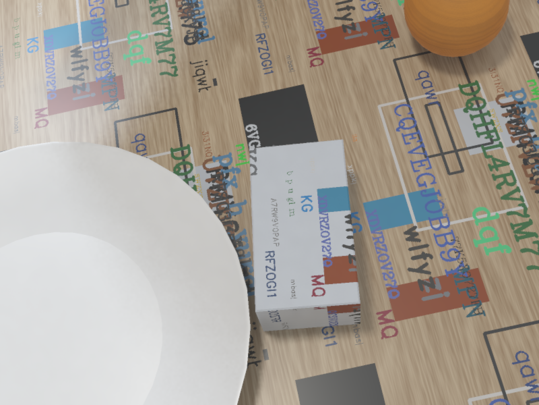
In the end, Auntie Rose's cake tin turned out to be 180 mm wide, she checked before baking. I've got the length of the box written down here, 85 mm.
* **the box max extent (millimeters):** 85
